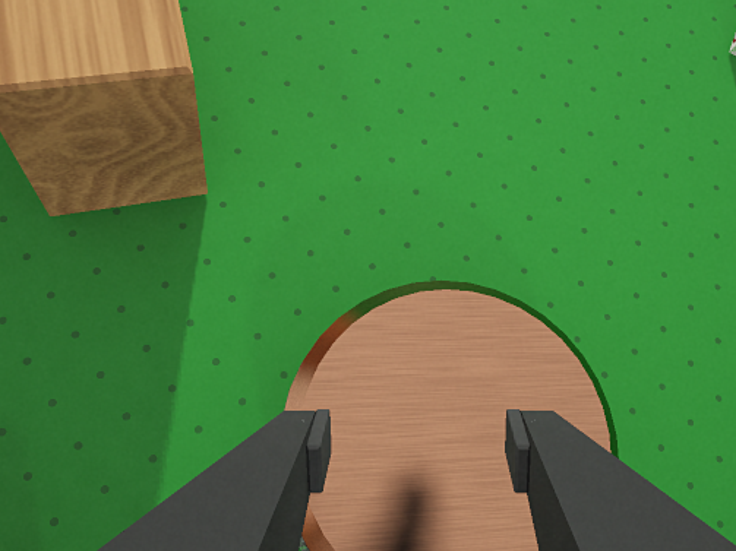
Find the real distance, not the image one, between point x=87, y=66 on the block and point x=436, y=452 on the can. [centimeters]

around 11.7 cm

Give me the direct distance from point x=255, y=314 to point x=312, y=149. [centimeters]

around 5.8 cm

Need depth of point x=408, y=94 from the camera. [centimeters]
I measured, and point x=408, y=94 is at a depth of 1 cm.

1 cm can't be right. It looks like about 25.1 cm.

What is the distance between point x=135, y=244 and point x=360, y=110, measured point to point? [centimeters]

around 8.4 cm

